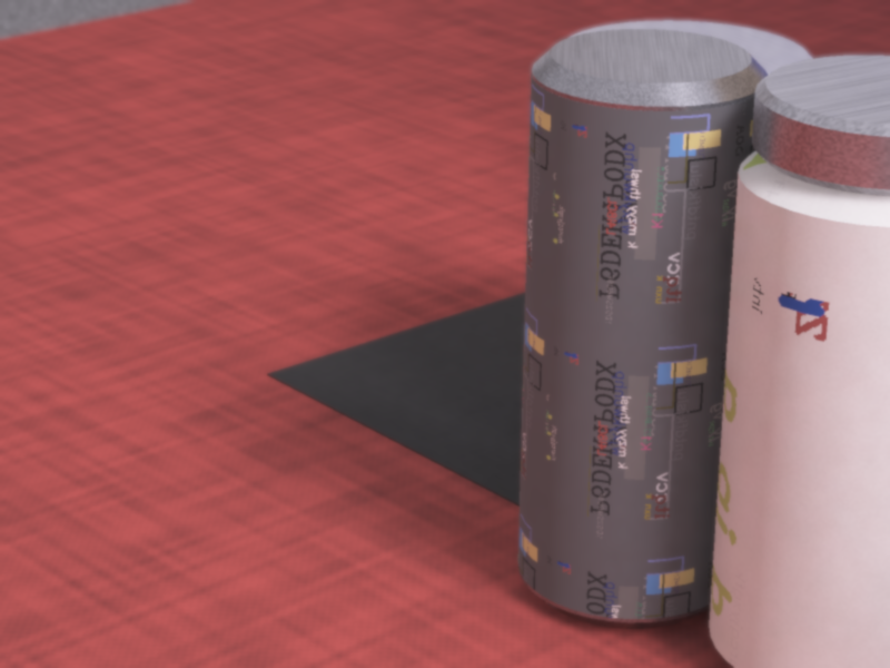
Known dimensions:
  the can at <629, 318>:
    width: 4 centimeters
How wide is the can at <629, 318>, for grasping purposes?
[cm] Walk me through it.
Real size ≈ 4.0 cm (your figure)
No estimate is needed, so the answer is 4.0 cm.
